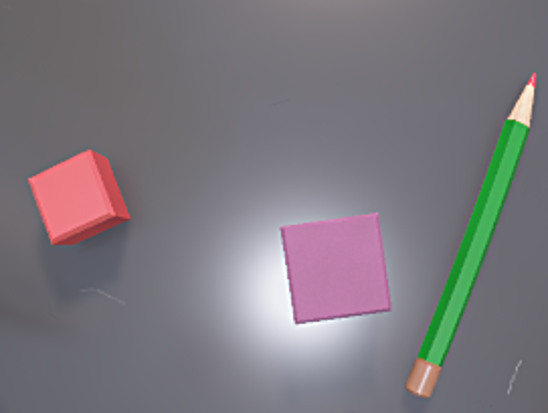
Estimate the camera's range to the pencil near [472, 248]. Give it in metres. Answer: 0.207
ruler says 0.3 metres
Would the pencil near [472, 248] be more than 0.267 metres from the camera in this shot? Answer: Yes
